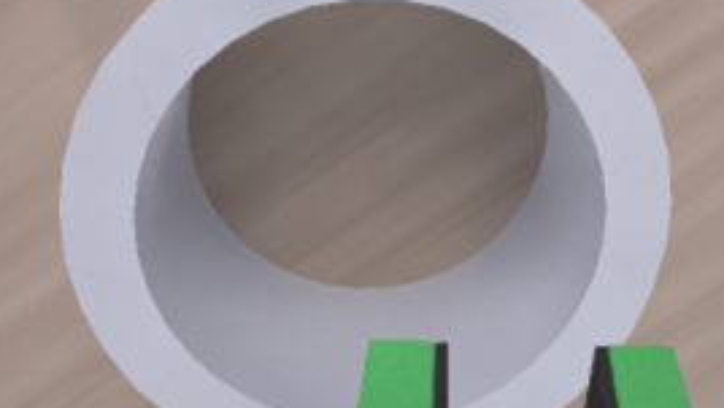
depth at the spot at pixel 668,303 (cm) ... 21
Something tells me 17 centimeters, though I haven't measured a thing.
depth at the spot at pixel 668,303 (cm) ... 21
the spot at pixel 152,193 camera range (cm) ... 16
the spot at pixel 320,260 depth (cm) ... 20
